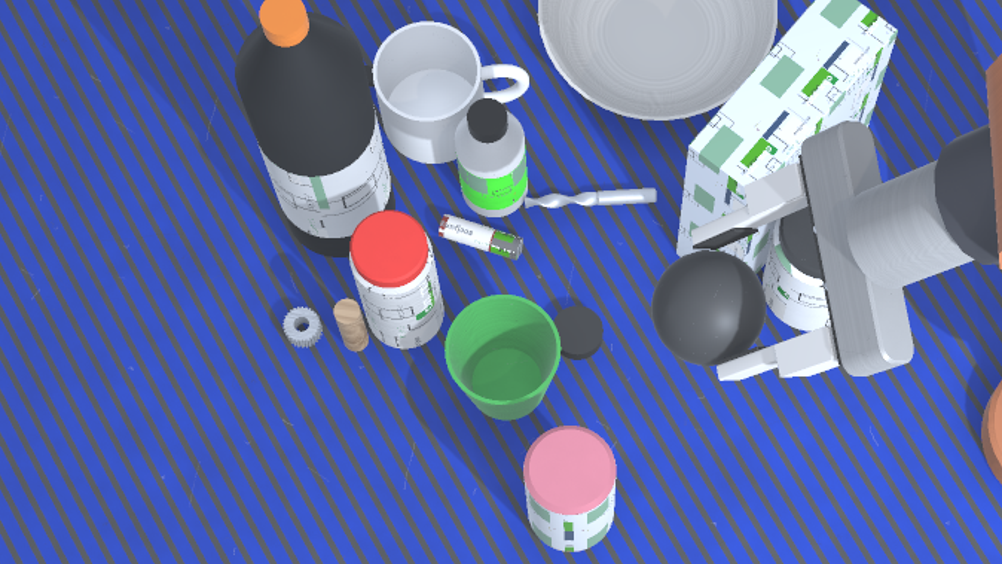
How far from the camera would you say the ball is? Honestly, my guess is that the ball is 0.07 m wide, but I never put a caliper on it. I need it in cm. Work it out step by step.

Actual span ≈ 7.1 cm
Edges: (656, 331), (761, 281)
Span in the image = √((761 − 656)² + (331 − 281)²) = 116 px
Focal length ≈ 2020 px
Distance from the camera = focal length × actual span / span in the image = 2020 × 7.1 / 116 = 123.6 cm
